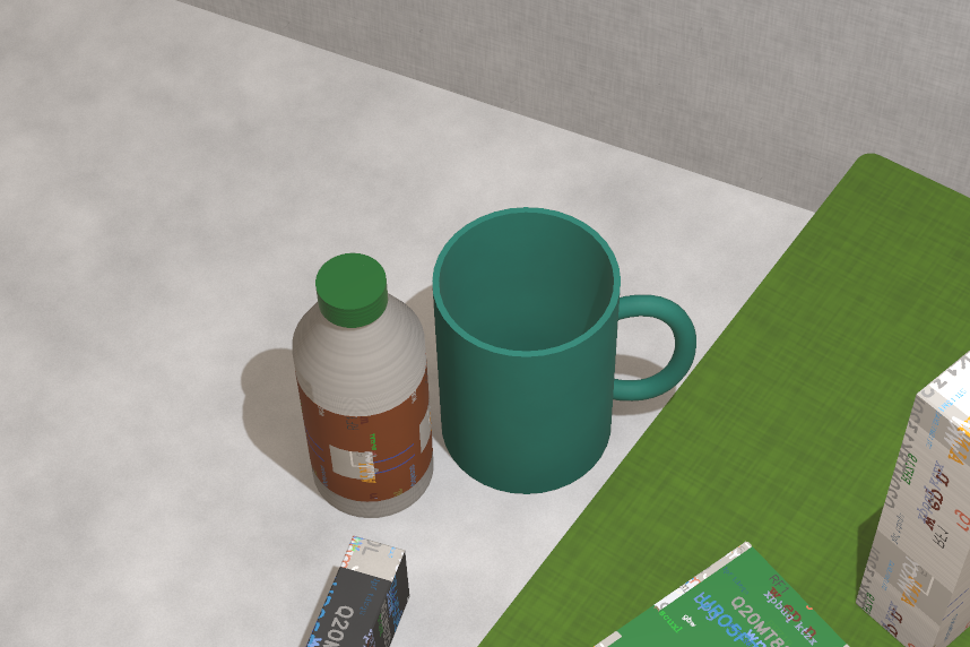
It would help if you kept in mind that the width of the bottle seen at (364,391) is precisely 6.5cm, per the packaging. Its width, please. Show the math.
Actual size = 6.5 cm (from the question)
Answer: 6.5 cm
